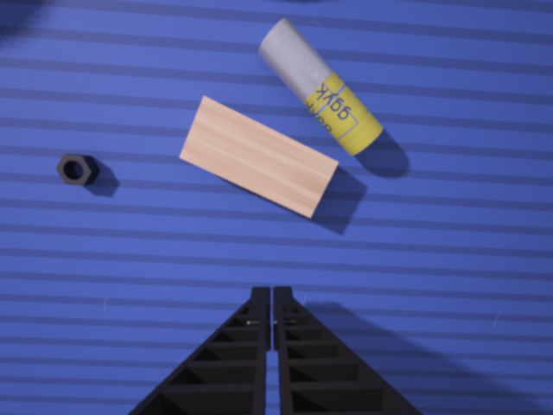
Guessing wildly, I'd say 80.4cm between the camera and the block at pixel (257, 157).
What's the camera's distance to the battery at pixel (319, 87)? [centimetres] 12.7cm
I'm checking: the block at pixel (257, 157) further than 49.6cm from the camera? No
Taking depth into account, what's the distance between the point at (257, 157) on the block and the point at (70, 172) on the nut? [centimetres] 10.5cm
